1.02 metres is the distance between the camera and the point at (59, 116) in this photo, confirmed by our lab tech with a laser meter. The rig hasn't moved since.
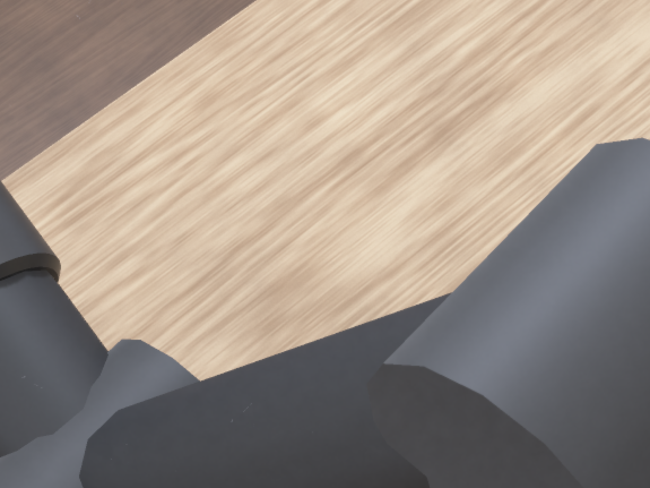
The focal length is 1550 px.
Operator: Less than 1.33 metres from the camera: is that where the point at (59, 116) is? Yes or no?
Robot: yes
